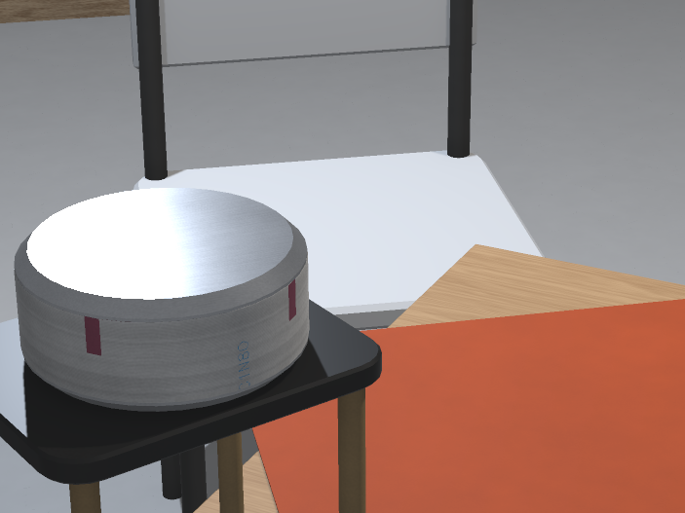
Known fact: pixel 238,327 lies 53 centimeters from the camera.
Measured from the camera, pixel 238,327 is 53 centimeters away.
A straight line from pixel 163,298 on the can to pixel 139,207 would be 6 centimeters long.
